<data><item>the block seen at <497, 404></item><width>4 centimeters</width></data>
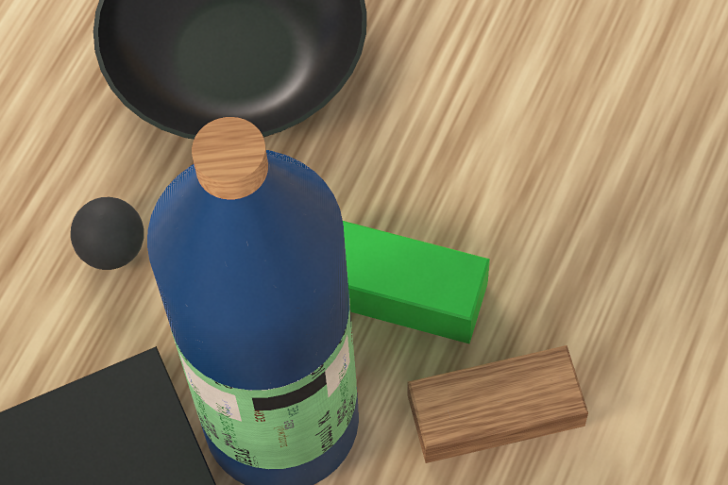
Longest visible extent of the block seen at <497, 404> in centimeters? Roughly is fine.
8 centimeters.
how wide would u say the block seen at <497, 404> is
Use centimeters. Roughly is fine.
4 centimeters.
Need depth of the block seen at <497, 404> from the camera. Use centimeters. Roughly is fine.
85 centimeters.
